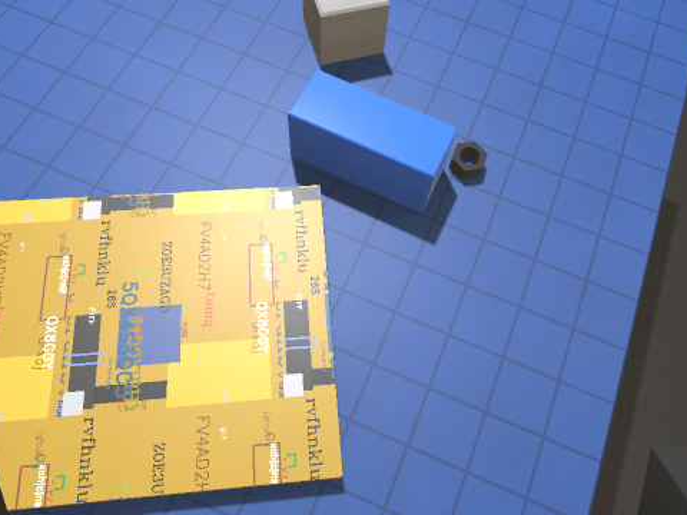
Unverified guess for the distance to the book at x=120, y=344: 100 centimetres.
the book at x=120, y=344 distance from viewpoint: 29 centimetres
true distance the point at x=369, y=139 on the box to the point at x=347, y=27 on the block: 9 centimetres
